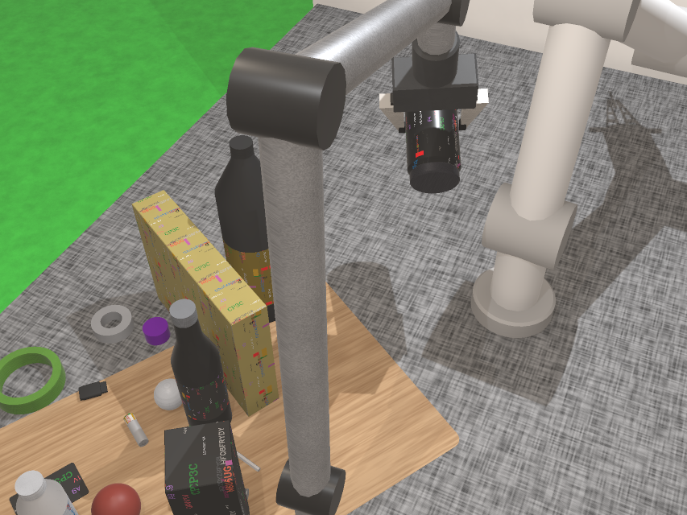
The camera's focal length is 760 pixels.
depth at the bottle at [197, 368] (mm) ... 920
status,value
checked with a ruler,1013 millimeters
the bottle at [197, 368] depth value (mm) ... 1013
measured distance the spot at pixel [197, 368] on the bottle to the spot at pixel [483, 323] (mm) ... 493
